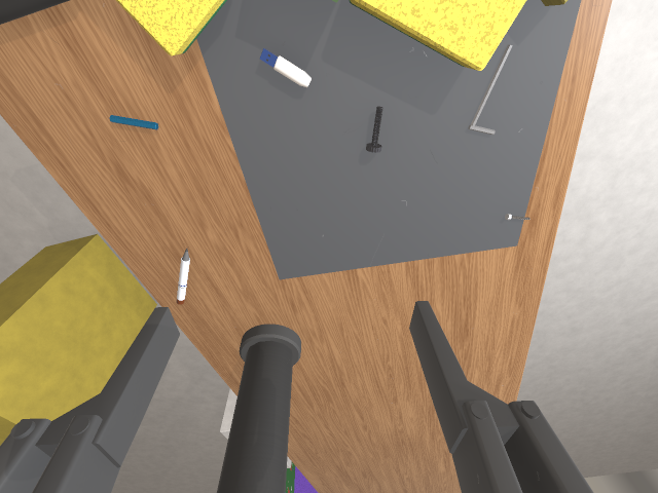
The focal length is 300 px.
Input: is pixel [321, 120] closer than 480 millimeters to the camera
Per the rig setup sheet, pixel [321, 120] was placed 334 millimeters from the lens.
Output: Yes.
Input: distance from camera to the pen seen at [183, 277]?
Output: 446 millimeters.
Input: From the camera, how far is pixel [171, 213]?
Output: 395 millimeters.
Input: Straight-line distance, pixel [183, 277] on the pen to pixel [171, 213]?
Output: 103 millimeters.
